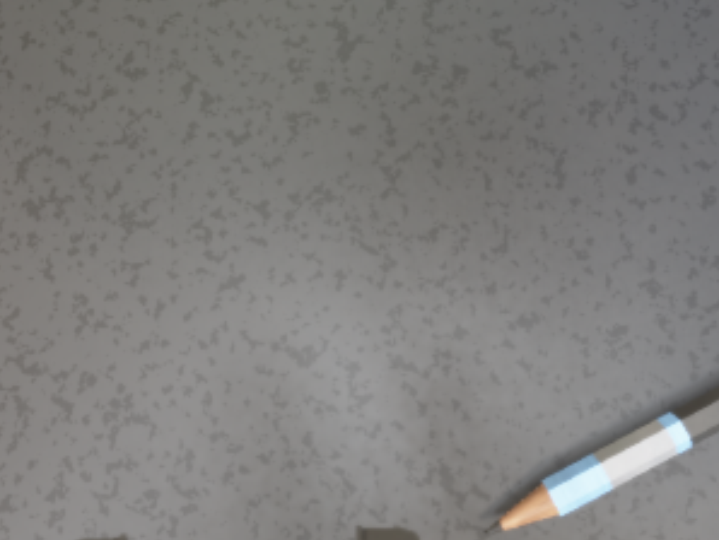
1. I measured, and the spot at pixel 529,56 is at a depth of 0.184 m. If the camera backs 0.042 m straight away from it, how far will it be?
0.226 m
